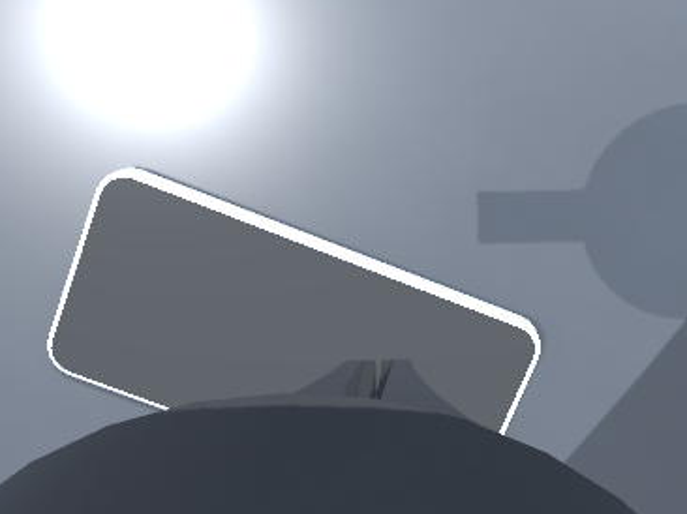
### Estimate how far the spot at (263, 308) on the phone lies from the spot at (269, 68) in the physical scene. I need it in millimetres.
Just about 80 mm.

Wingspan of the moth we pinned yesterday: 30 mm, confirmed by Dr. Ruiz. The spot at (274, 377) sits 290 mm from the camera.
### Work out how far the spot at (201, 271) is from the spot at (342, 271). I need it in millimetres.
It comes to 46 mm.

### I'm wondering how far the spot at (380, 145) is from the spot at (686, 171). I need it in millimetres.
It comes to 102 mm.

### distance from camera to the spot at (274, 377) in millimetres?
The depth is 290 mm.

